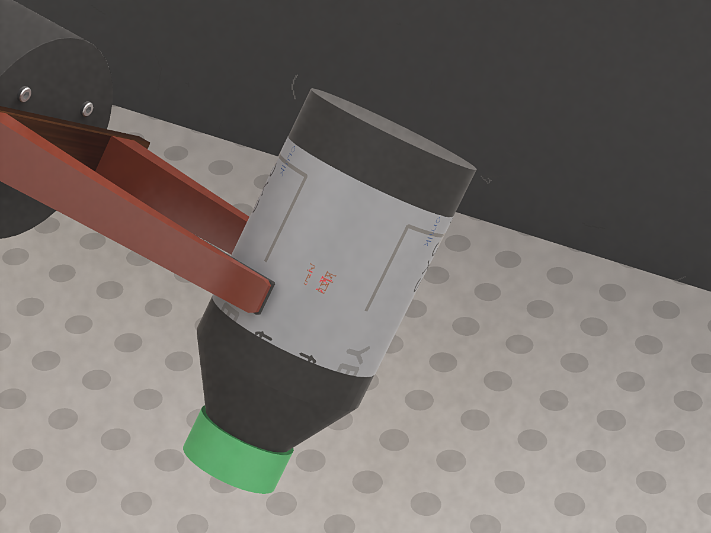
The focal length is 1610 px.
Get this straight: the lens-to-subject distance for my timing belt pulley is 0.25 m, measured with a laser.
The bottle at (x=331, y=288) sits 0.439 m from the camera.
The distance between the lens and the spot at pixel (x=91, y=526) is 0.627 m.
